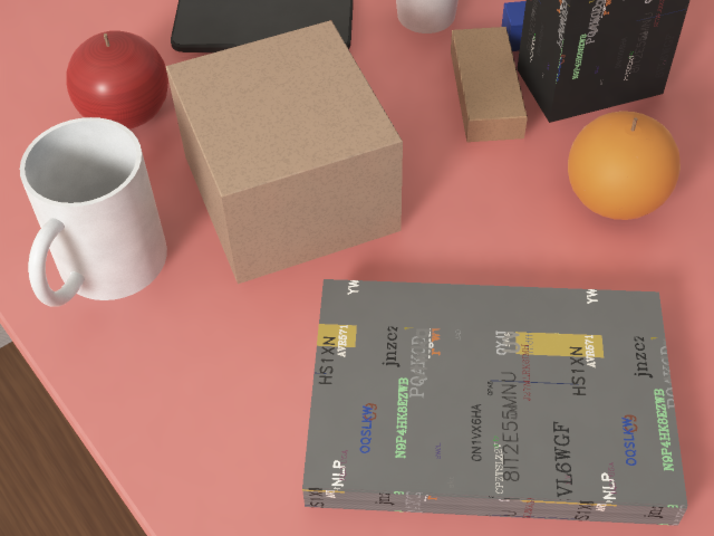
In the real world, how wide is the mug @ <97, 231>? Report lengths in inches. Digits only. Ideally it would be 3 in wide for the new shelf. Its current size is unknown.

2.9

